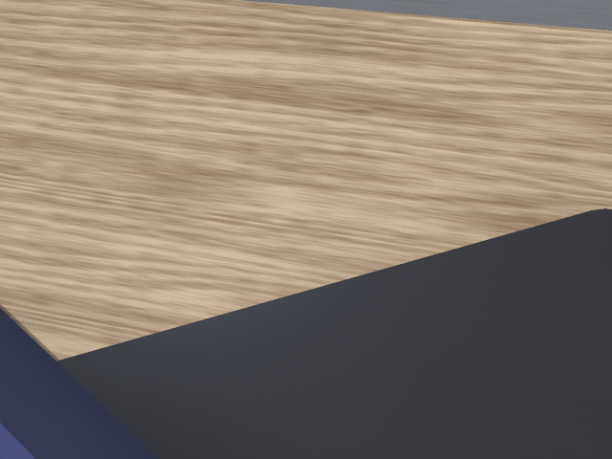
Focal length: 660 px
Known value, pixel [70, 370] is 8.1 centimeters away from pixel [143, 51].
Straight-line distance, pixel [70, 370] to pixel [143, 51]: 8.1 centimeters.
